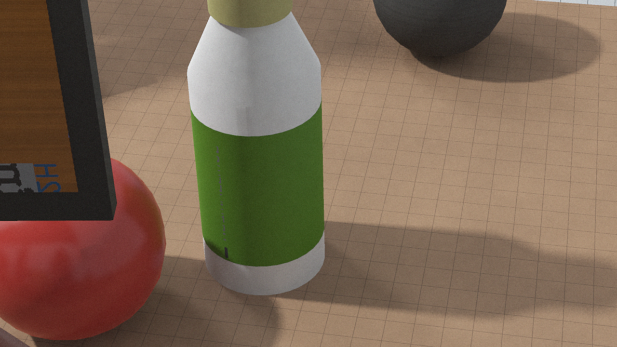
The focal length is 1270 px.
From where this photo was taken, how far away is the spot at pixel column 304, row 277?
0.502 meters

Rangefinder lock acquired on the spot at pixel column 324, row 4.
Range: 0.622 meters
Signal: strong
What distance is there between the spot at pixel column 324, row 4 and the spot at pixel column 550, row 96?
0.129 meters

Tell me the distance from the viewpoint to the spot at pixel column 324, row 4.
0.622 meters

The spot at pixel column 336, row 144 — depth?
0.527 meters

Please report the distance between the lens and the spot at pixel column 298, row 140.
0.42 meters

